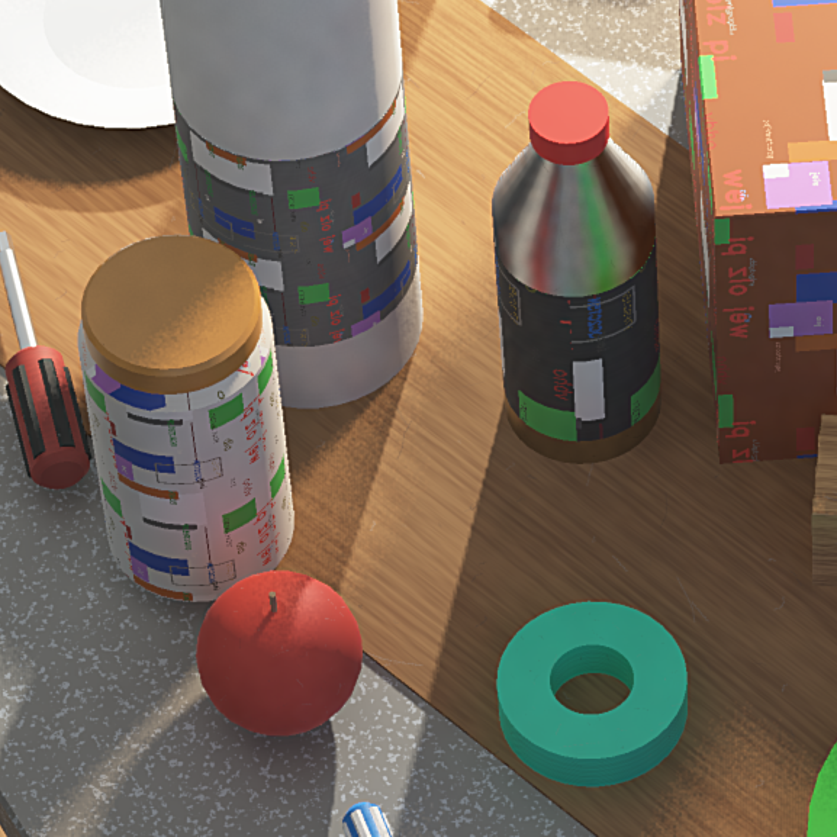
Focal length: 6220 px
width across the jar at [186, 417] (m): 0.07
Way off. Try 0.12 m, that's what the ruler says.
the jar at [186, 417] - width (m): 0.12
